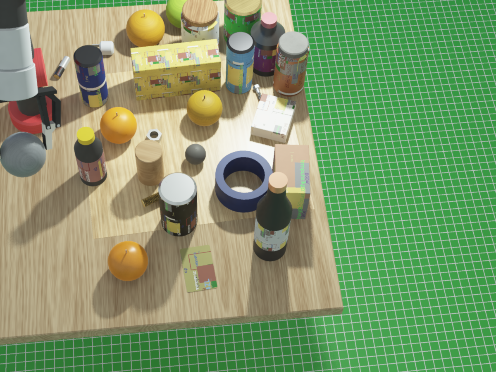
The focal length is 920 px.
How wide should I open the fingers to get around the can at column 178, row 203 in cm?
6
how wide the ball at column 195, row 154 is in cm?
4
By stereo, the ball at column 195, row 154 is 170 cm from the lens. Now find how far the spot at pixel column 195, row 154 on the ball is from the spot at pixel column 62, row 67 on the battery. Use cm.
35
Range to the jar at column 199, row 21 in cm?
175
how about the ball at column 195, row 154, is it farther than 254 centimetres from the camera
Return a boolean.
false
